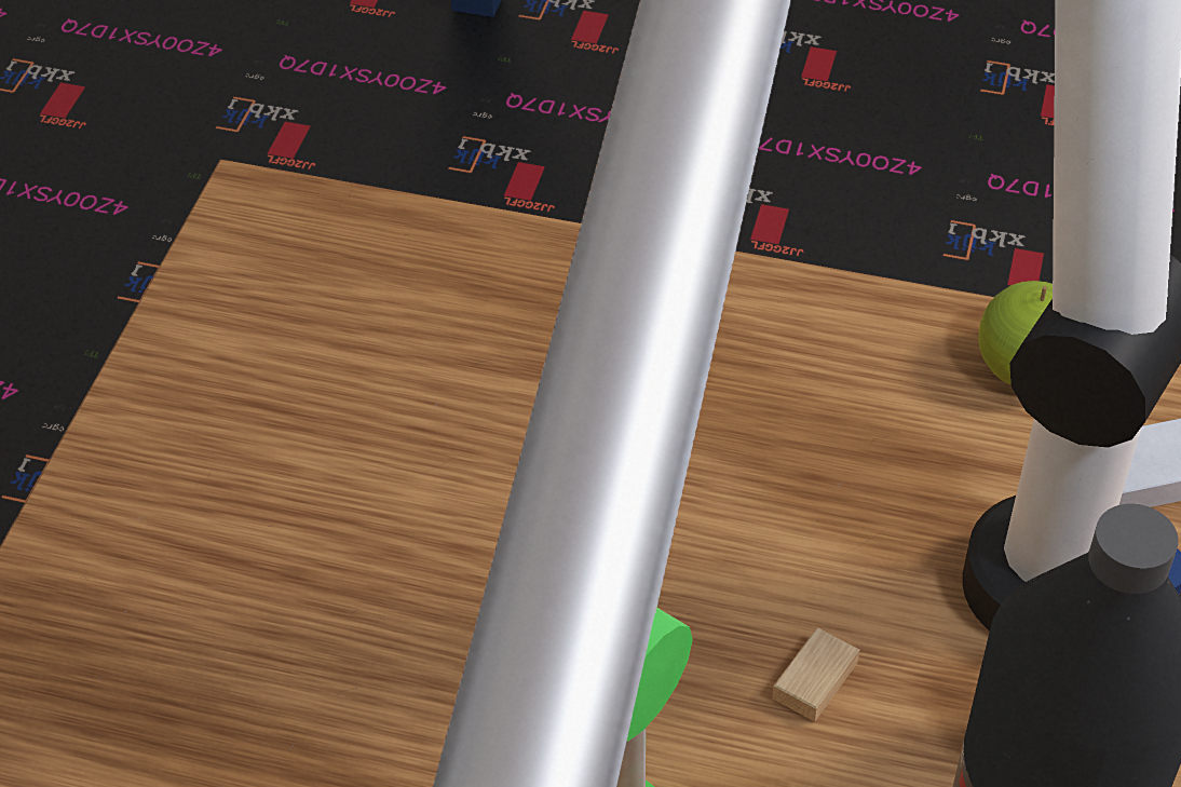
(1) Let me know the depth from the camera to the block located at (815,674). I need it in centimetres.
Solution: It's roughly 106.6 cm from the lens.
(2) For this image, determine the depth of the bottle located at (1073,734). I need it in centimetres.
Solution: Approximately 78.2 cm.
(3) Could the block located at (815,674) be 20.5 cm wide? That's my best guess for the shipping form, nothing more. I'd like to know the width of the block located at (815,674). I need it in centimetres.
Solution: I'd say 2.8 cm.
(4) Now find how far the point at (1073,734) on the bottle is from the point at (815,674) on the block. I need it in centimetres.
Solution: It comes to 29.2 cm.
